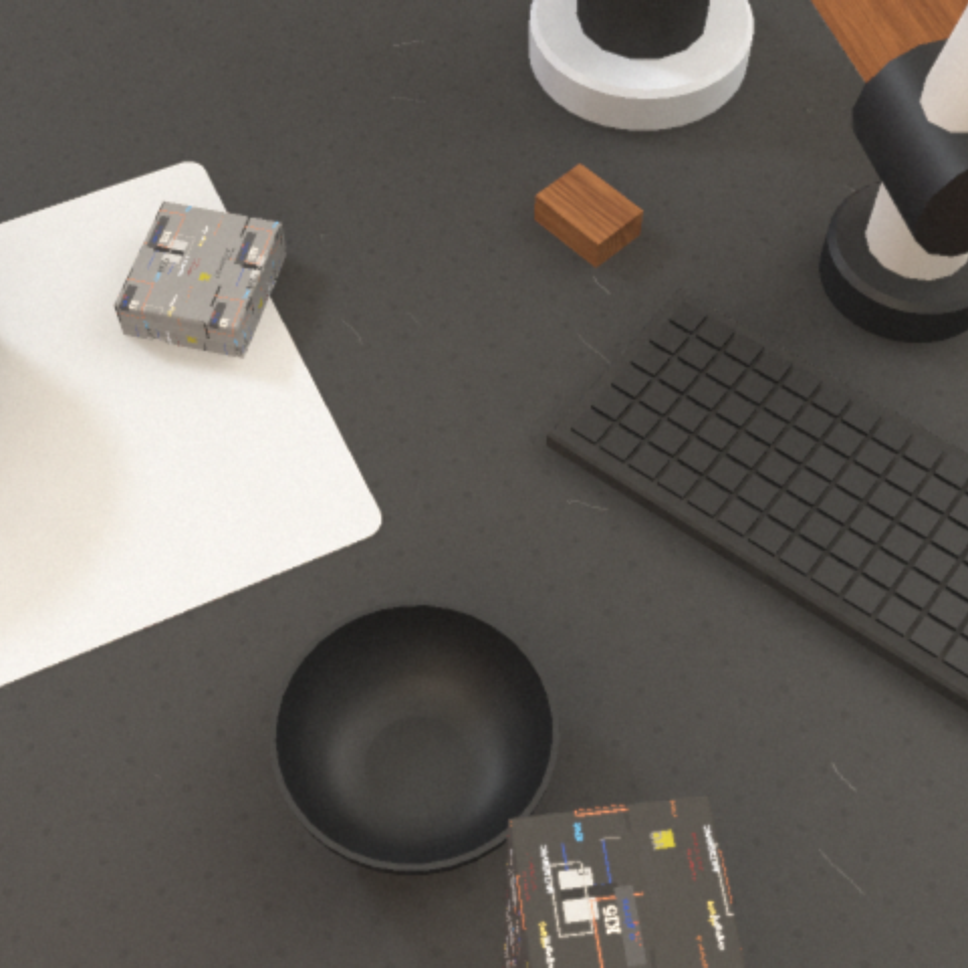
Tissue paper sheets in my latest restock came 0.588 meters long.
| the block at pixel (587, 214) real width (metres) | 0.058 |
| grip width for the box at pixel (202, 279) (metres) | 0.078 |
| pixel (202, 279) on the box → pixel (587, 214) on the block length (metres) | 0.23 |
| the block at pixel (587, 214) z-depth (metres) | 0.91 |
